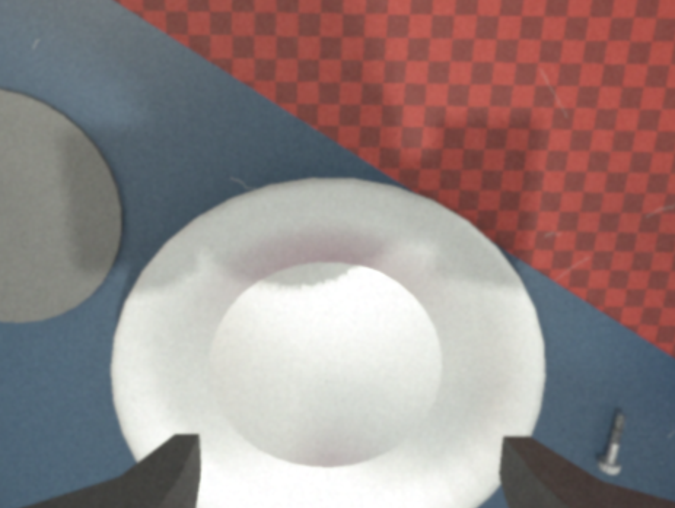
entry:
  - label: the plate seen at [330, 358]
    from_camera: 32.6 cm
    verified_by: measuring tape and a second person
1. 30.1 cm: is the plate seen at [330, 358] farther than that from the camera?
yes
